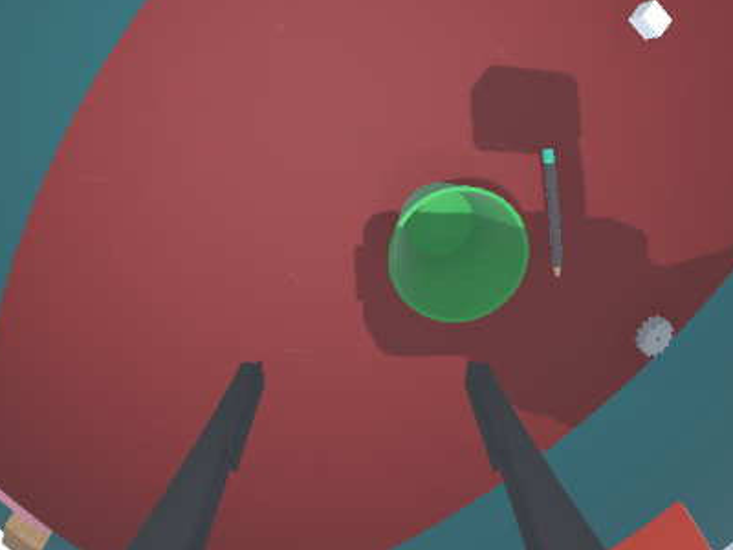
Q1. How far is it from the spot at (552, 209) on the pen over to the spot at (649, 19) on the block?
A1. 19.5 cm

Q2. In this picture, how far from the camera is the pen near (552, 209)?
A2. 33.4 cm

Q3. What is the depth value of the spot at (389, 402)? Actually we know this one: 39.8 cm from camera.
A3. 39.8 cm

